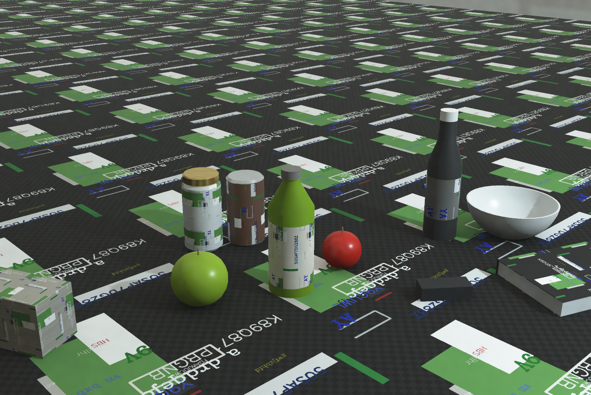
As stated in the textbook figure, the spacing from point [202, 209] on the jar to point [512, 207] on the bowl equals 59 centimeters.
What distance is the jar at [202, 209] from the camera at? The camera is 116.9 centimeters from the jar at [202, 209].
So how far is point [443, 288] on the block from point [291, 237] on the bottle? I get 24.1 centimeters.
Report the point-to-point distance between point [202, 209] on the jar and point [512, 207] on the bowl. It's 59 centimeters, as stated.
